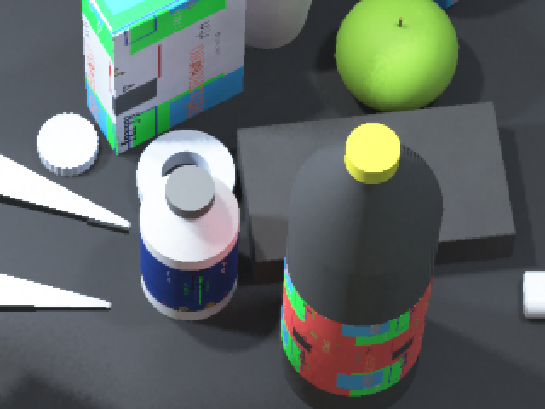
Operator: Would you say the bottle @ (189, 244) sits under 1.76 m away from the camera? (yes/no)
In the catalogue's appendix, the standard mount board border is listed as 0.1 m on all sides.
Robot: no
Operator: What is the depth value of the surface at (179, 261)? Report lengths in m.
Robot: 2.26 m
